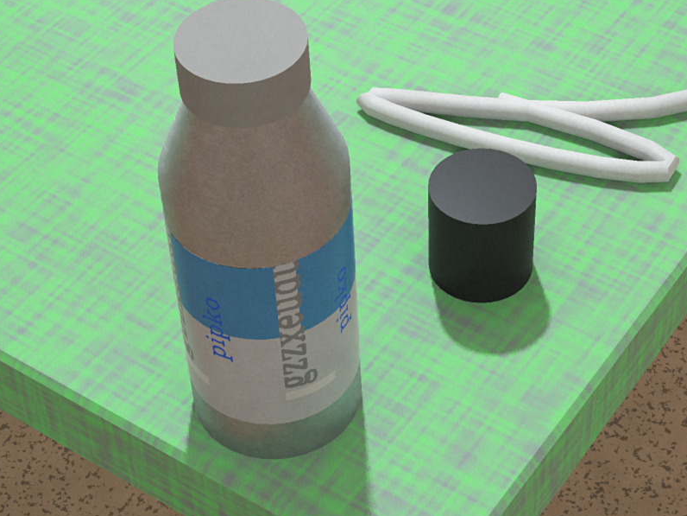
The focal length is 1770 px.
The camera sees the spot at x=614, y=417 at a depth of 130 cm.
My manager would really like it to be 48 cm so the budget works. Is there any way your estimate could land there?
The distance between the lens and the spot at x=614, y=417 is 130 cm.
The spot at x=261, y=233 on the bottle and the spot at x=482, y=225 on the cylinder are 9 cm apart.
